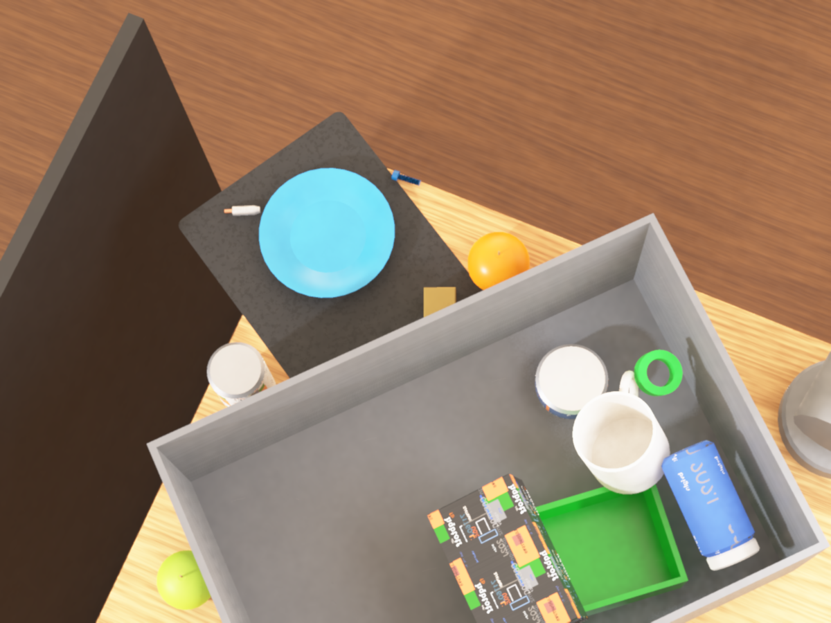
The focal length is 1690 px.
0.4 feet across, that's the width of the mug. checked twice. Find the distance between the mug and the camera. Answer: Roughly 7.9 feet
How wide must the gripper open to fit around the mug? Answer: 0.4 feet
